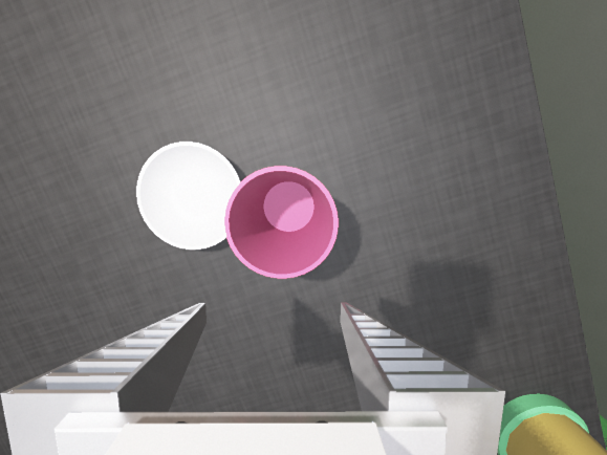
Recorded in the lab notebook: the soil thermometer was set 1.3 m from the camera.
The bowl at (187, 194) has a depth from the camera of 0.302 m.
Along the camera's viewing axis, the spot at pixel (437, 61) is 0.281 m out.
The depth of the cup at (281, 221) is 0.306 m.
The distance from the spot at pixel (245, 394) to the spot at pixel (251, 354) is 0.05 m.
